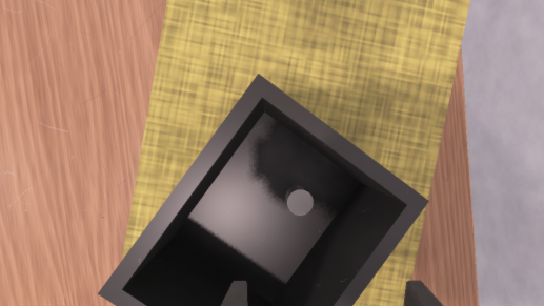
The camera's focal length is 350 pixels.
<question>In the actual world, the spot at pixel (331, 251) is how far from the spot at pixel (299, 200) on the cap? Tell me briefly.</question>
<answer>4 centimetres</answer>
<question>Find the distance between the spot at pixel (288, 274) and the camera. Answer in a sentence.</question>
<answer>The camera is 25 centimetres from the spot at pixel (288, 274).</answer>
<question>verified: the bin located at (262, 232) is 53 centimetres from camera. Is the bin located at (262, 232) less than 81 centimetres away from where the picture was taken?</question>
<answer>yes</answer>
